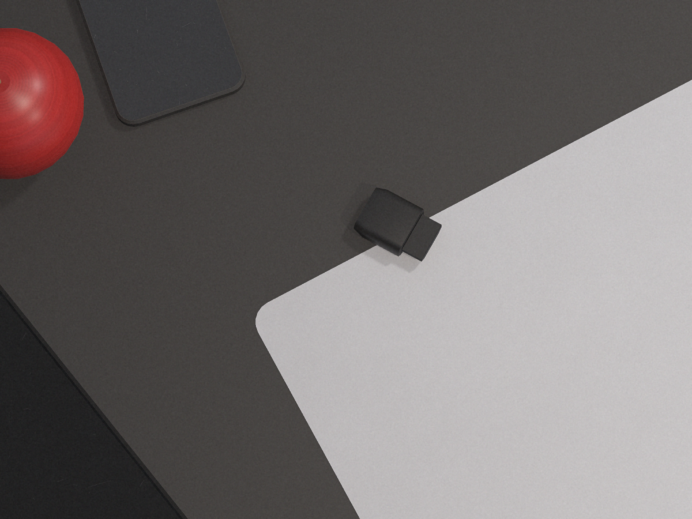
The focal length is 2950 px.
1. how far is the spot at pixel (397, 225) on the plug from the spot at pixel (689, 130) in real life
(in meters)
0.18m
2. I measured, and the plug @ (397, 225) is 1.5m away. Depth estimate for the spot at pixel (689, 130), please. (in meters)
1.52m
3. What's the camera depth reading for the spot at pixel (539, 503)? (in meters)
1.48m
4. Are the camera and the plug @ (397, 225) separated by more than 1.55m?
No
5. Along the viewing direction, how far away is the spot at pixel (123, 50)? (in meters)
1.53m
